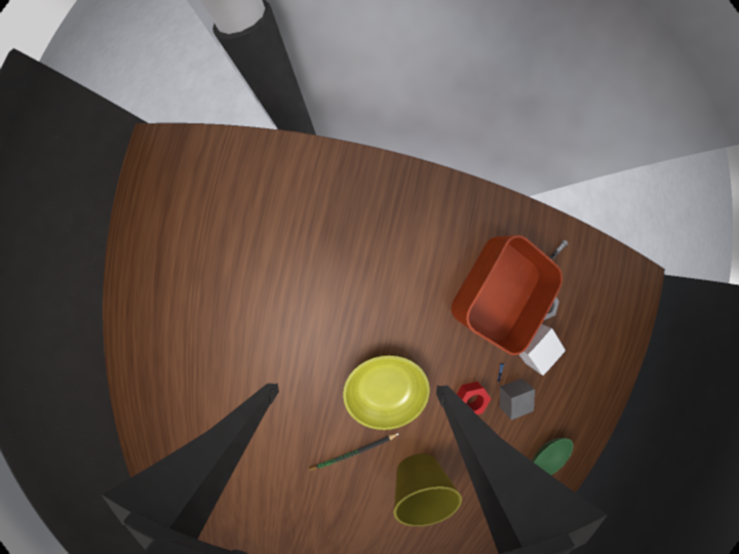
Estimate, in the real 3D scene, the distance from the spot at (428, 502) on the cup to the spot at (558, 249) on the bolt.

38.3 centimetres.

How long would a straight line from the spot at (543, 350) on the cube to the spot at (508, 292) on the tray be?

8.3 centimetres.

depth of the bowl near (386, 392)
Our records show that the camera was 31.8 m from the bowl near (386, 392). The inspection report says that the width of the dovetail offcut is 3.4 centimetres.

That 31.8 m doesn't fit this picture. I'd estimate 31.8 centimetres.

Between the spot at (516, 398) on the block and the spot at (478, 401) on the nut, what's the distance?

5 centimetres.

